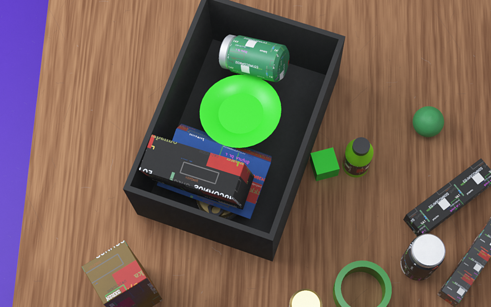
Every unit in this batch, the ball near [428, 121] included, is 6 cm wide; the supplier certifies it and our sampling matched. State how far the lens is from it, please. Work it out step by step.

Actual size ≈ 6.0 cm (given)
Endpoints: (417, 110), (439, 132)
Apparent size = √((439 - 417)² + (132 - 110)²) = 31 px
Focal length ≈ 900 px
Distance from the camera = focal length · actual size / apparent size = 900 · 6.0 / 31 = 174.2 cm
